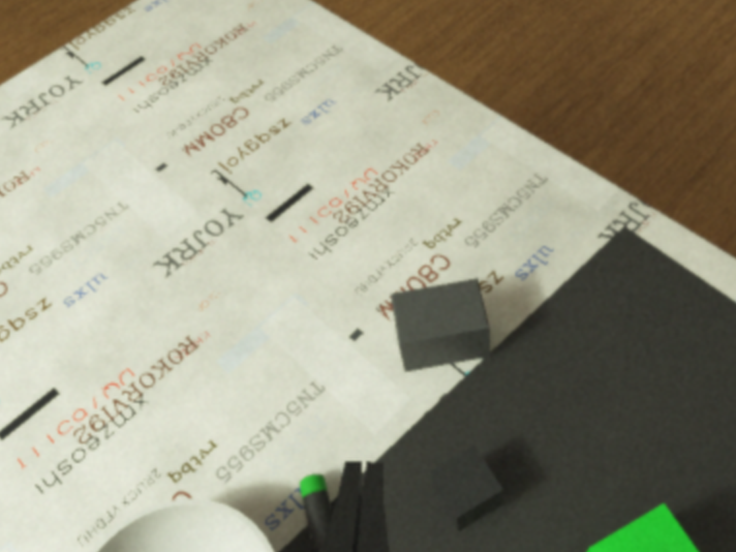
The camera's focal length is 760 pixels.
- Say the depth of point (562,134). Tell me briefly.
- Depth: 148 cm.
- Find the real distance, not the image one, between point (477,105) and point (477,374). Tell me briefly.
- Looks like 24.2 cm.
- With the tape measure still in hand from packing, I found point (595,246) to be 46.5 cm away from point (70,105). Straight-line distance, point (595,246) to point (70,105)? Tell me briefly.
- I'll go with the given 46.5 cm.
